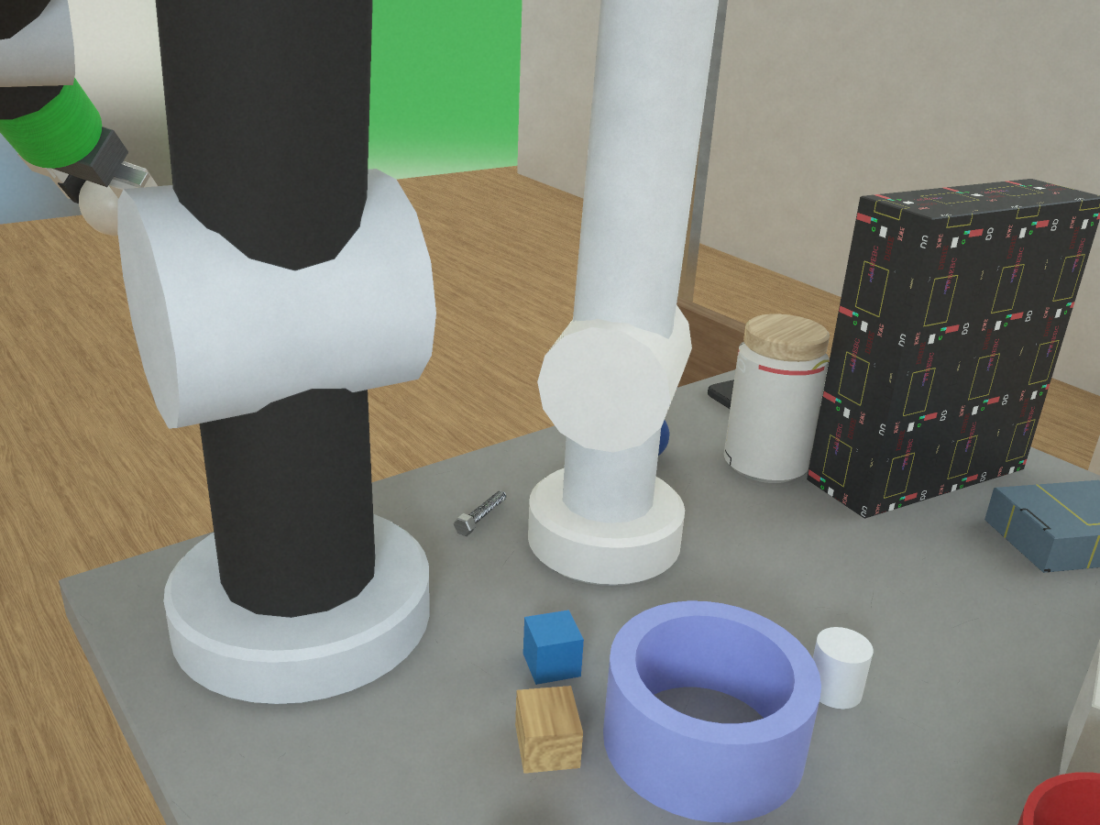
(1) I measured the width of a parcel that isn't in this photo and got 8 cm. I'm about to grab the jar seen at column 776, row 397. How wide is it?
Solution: 6.2 cm
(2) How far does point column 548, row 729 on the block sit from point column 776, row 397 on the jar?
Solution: 32.3 cm
